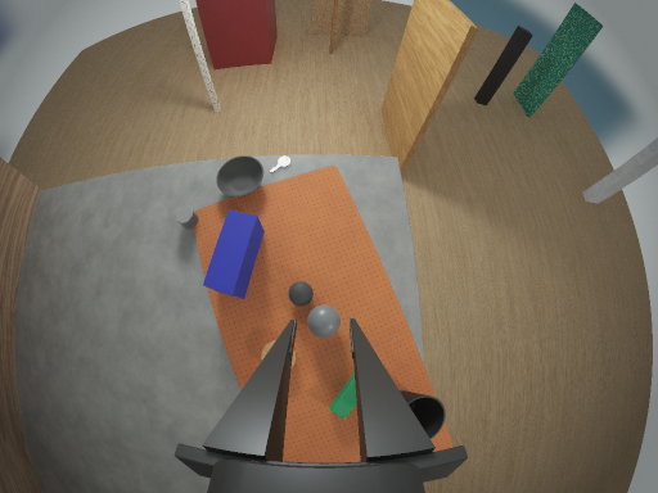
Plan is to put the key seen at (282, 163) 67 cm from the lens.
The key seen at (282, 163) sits 54.5 cm from the camera.
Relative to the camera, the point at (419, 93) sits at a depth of 115 cm.
